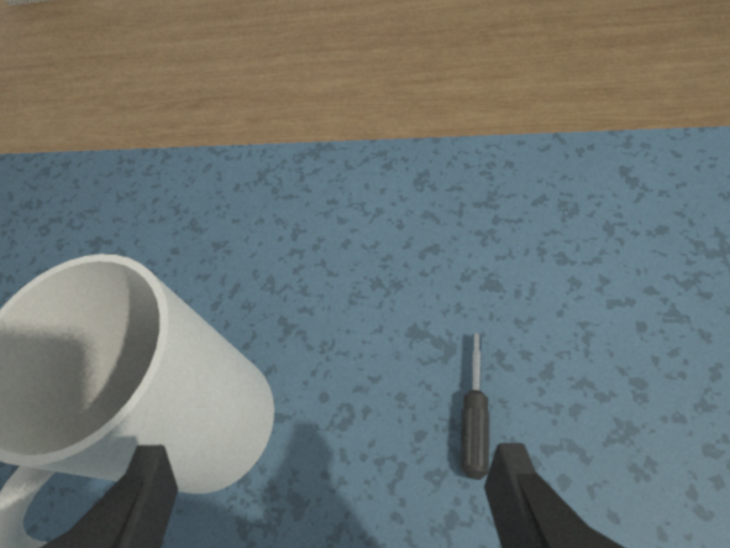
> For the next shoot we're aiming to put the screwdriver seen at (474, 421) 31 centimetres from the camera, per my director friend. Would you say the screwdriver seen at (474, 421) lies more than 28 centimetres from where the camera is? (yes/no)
no
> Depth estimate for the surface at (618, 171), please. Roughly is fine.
Along the camera's viewing axis, the surface at (618, 171) is 29 centimetres out.
